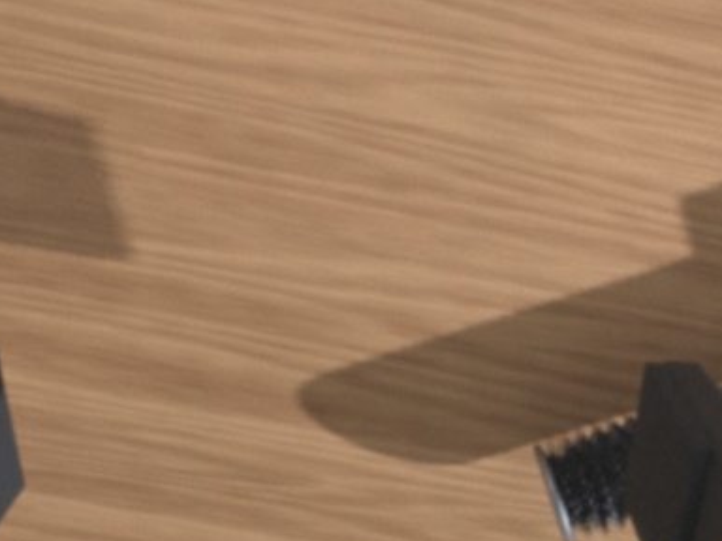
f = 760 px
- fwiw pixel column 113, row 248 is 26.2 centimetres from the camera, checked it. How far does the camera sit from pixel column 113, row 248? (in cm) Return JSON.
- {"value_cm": 26.2}
